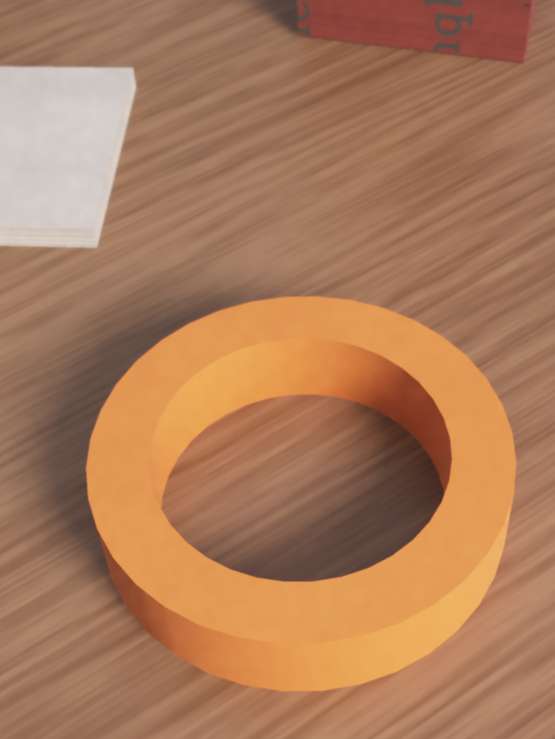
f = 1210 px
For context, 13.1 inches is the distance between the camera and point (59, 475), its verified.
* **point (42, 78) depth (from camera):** 17.2 inches
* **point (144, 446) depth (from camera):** 12.1 inches
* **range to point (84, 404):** 13.7 inches
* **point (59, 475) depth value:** 13.1 inches
